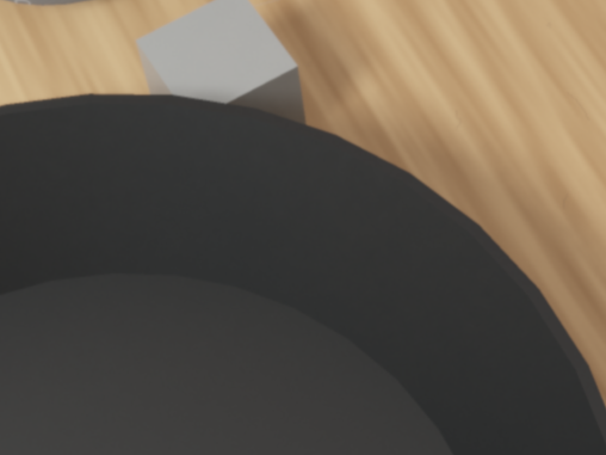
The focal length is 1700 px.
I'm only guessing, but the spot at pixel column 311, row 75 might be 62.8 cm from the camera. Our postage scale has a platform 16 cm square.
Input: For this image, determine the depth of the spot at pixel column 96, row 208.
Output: approximately 42.4 cm
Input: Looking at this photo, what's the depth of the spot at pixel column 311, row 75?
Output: approximately 46.5 cm
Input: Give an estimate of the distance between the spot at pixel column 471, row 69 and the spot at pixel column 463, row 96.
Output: approximately 0.9 cm
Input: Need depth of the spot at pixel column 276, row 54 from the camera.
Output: approximately 43.1 cm
